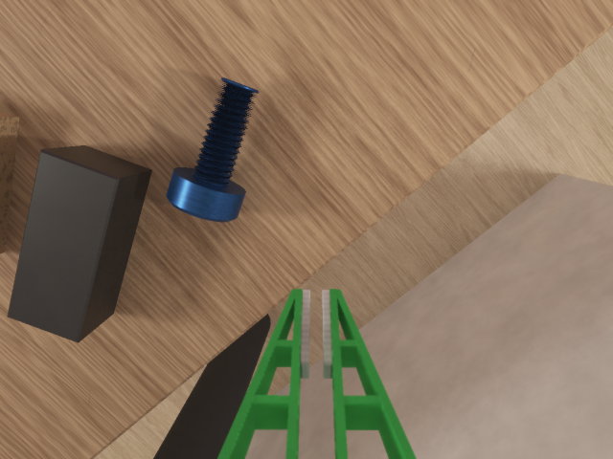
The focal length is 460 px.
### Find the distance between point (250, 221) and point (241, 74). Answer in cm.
7.9 cm

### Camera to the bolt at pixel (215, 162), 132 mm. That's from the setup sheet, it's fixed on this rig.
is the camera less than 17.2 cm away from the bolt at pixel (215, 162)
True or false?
True

